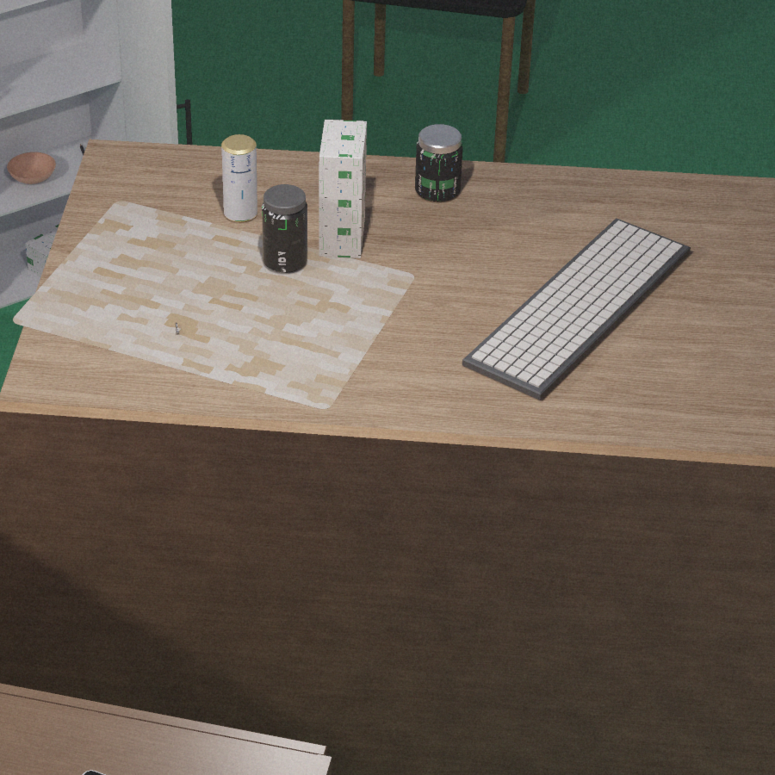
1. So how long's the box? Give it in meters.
0.21
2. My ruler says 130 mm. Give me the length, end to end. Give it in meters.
0.13
